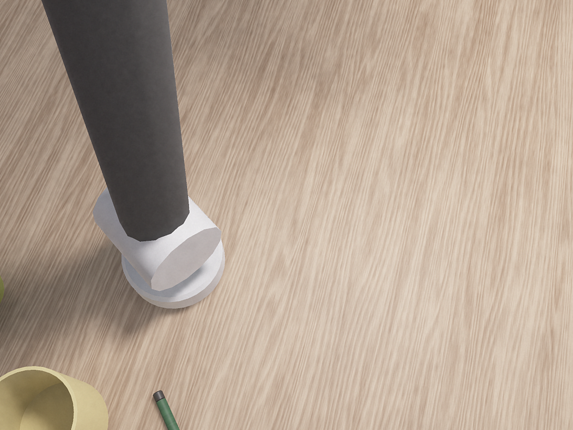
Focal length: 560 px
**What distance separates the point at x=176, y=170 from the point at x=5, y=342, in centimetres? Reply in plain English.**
About 32 cm, straight-line.

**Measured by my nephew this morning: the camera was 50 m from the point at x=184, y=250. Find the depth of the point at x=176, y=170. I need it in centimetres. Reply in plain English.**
Approximately 41.6 cm.

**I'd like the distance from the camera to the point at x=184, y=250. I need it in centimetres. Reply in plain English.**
It looks closer to 49.5 cm, so I'd double-check that 50 m.

